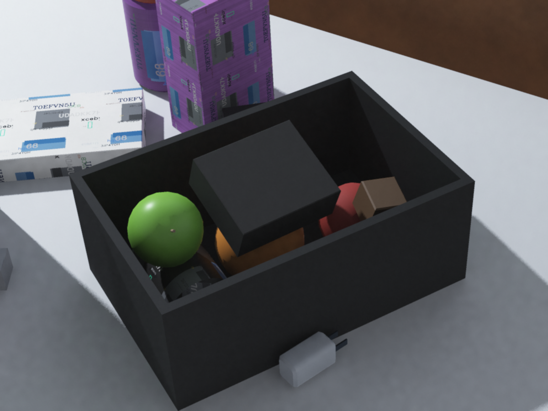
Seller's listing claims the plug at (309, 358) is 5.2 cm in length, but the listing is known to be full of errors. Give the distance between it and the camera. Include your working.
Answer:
Actual size ≈ 5.3 cm
Endpoints: (282, 375), (333, 342)
Size in pixels = √((333 - 282)² + (375 - 342)²) = 61 px
Focal length ≈ 1080 px
Depth = focal length × actual size / size in pixels = 1080 × 5.3 / 61 = 93.8 cm
